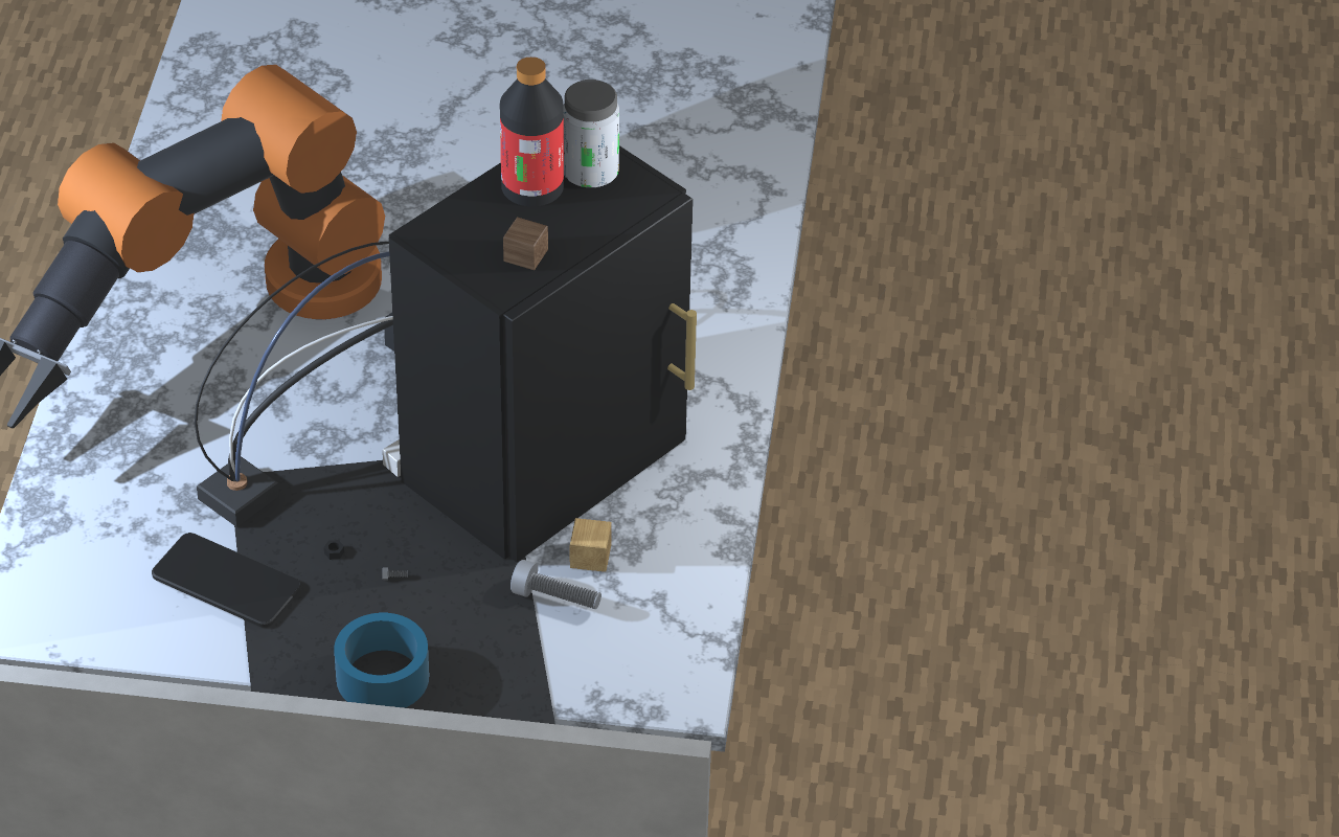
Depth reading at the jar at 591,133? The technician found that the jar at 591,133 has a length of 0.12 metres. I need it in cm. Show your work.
Physical size ≈ 12.0 cm (as stated)
Opposite edges: (591, 80), (591, 187)
Size in the image = 187 - 80 = 107 px
Focal length ≈ 3580 px
Depth = focal length × physical size / size in the image = 3580 × 12.0 / 107 = 401.5 cm
